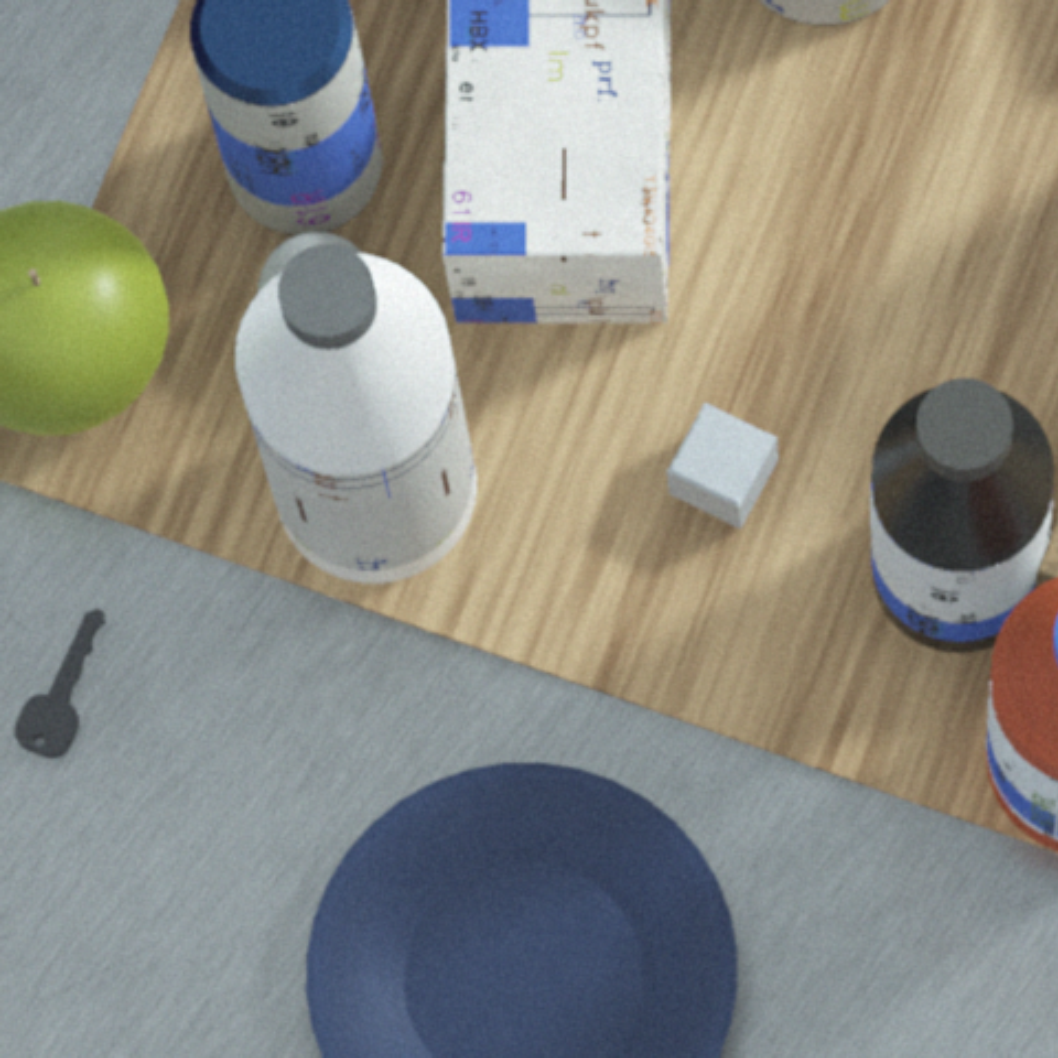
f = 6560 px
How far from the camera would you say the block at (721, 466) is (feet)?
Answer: 7.2 ft
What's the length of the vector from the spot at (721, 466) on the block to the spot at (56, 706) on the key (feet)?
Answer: 0.8 ft
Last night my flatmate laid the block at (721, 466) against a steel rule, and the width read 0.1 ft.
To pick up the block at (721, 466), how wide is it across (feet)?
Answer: 0.1 ft
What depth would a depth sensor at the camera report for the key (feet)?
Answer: 7.2 ft
